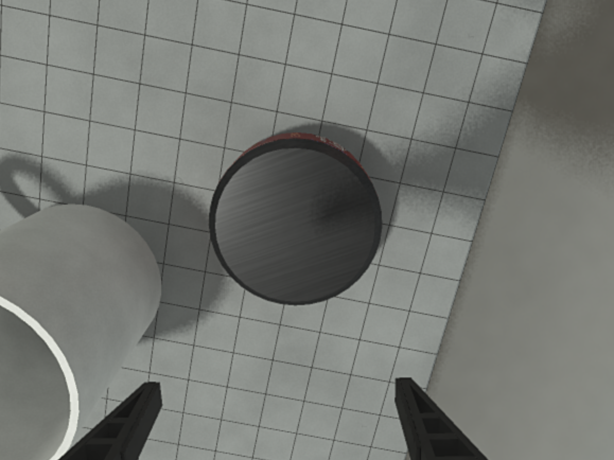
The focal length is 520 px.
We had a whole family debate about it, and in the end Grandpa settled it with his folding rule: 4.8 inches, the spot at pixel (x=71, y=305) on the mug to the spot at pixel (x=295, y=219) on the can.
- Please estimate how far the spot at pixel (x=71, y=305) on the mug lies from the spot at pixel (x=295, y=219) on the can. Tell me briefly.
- Straight line: 4.8 inches.
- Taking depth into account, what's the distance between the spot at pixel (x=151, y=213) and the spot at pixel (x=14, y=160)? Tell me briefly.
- Straight line: 3.6 inches.
